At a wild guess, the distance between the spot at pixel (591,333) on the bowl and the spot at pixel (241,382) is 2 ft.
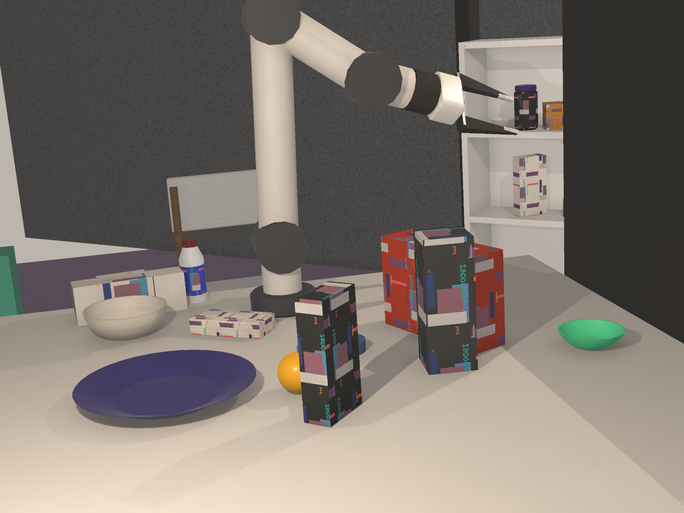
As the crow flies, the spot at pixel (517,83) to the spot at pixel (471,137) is 0.7 ft.
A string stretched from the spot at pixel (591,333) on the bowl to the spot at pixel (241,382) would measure 1.8 ft.
